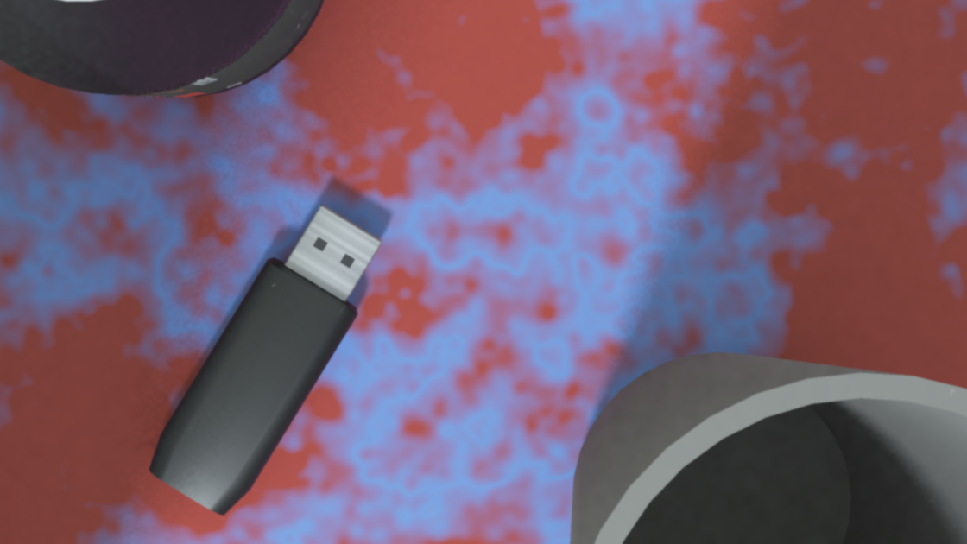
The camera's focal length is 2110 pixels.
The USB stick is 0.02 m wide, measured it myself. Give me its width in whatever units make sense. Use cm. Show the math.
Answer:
Real size = 2.0 cm (as stated)
Answer: 2.0 cm
